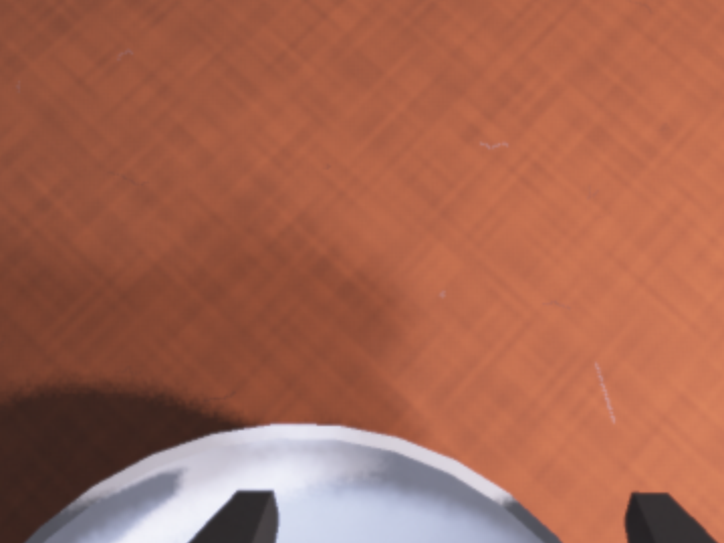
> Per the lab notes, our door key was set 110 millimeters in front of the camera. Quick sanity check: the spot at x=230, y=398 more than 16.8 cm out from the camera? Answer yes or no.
yes
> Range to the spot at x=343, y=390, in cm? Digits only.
19.9
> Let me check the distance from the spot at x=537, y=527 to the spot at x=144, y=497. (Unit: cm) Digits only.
9.2
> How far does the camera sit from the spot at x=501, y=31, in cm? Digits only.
22.1
